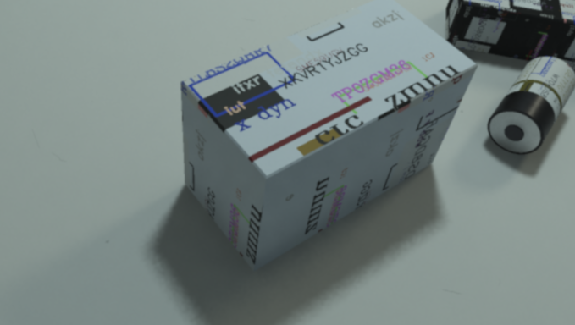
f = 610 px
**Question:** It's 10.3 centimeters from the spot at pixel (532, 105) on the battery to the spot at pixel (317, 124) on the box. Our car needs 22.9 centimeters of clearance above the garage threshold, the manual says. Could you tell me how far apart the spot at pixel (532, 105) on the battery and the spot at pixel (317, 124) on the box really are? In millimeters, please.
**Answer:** 103

